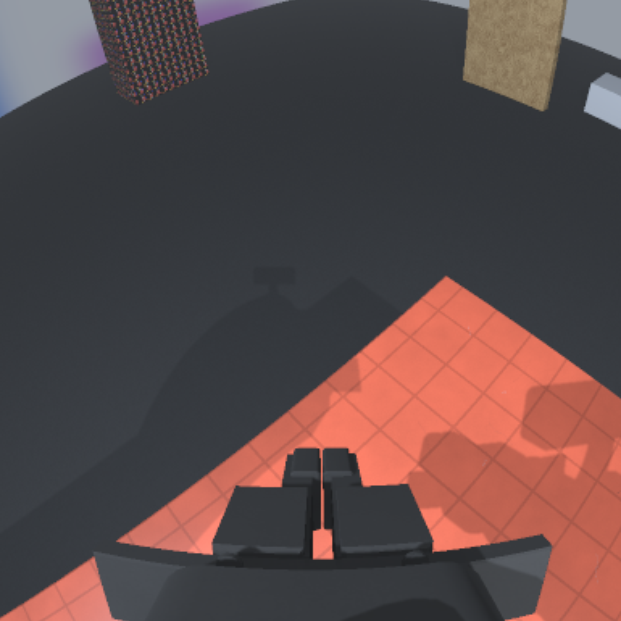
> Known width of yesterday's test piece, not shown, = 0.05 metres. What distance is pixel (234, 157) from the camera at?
The range from the camera to pixel (234, 157) is 1.945 metres.
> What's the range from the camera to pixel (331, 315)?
The camera is separated from pixel (331, 315) by 1.32 metres.
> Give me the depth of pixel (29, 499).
Measured from the camera, pixel (29, 499) is 0.994 metres away.
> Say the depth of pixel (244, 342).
The distance between the lens and pixel (244, 342) is 1.286 metres.
